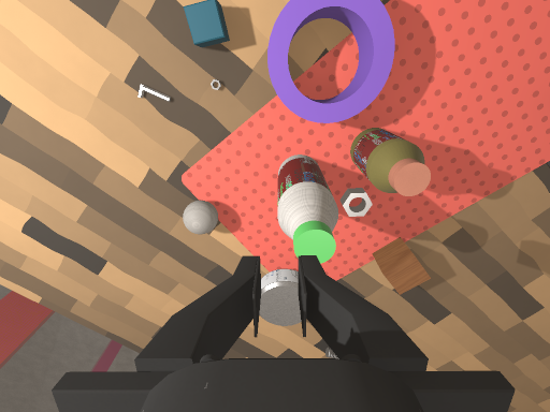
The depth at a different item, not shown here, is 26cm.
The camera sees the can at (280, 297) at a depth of 37.8cm.
